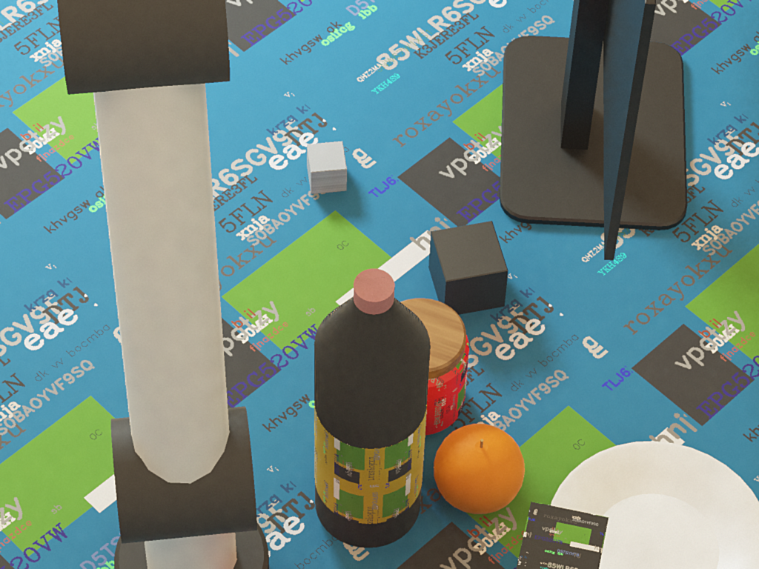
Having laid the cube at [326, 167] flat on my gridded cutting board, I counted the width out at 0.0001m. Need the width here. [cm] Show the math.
0.0001m can't be right, so I'll go by the picture.
Depth ≈ 219.1 cm
Edge pixels: (308, 169), (345, 165)
Size in pixels = √((345 - 308)² + (169 - 165)²) = 37 px
Focal length ≈ 2430 px
Physical size = depth · size in pixels / focal length = 219.1 · 37 / 2430 = 3.3 cm
